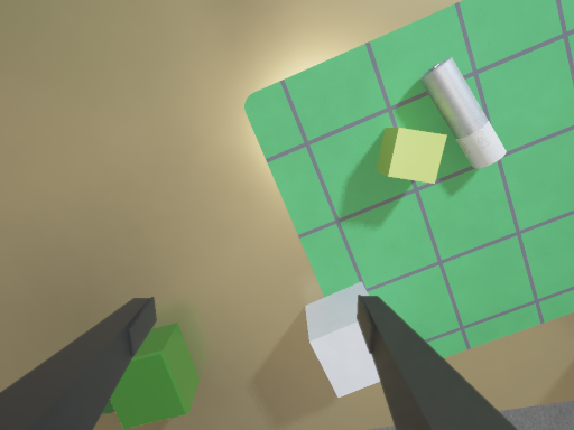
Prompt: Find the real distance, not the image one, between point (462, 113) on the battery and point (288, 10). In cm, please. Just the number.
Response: 12.5

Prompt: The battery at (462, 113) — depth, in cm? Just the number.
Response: 21.6

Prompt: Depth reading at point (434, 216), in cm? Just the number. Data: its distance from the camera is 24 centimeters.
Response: 24

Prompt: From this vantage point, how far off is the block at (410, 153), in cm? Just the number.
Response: 20.2

